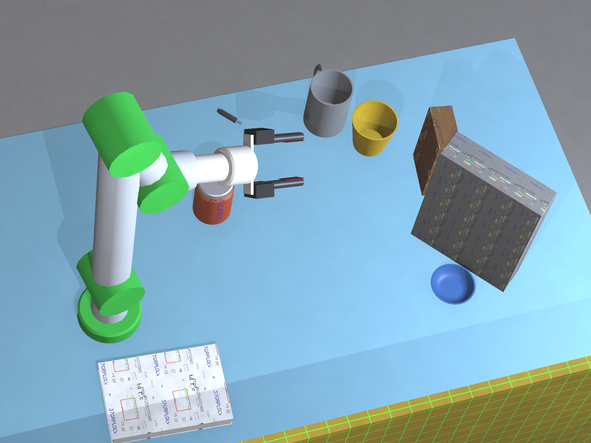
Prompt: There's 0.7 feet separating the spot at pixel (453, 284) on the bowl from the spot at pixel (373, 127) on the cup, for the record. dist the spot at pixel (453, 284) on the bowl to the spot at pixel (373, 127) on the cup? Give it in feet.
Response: 0.7 feet

